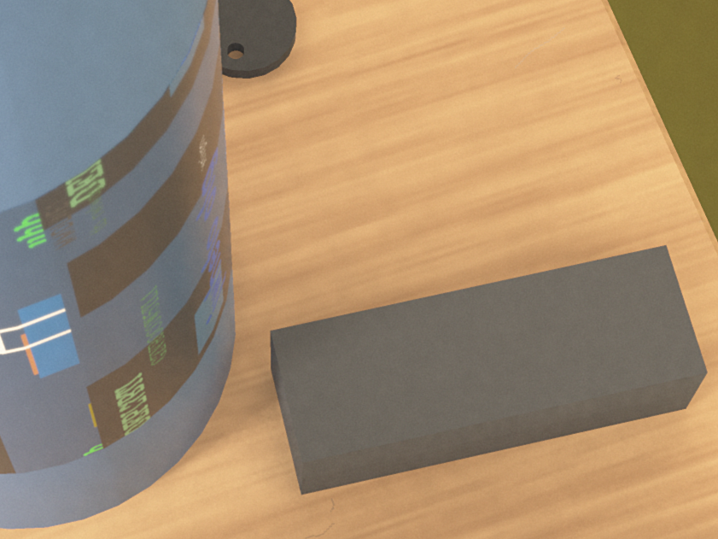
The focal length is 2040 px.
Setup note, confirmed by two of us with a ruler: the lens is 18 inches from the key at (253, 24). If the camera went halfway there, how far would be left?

It works out to 9 inches.

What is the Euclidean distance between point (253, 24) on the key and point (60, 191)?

The distance from point (253, 24) on the key to point (60, 191) is 7.3 inches.

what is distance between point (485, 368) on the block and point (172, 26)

The direct distance between point (485, 368) on the block and point (172, 26) works out to 6.1 inches.

